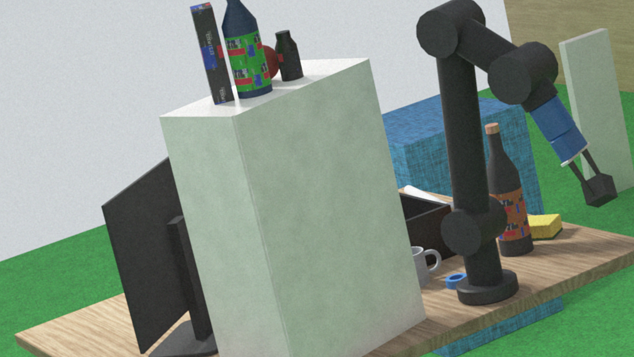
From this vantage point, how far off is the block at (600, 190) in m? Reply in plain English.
The camera is 3.37 m from the block at (600, 190).
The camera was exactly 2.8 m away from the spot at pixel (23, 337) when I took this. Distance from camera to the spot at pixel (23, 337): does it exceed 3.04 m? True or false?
false
